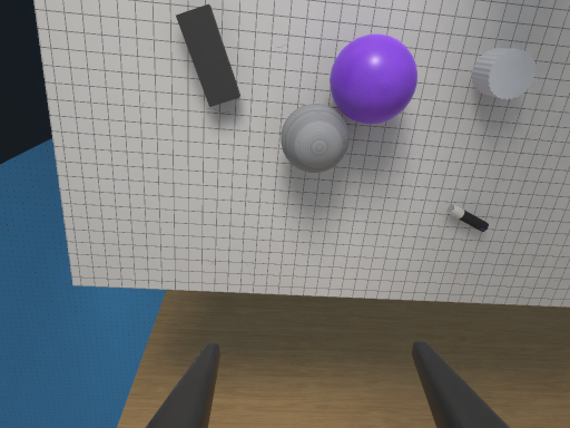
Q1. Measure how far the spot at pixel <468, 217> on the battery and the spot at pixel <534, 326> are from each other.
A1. 77.6 centimeters.

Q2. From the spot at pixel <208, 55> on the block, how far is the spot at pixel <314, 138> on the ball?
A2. 10.7 centimeters.

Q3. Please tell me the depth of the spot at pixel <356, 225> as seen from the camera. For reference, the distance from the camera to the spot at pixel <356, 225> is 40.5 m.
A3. 40.5 m can't be right. It looks like about 40.5 centimeters.

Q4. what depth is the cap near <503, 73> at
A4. 32.5 centimeters.

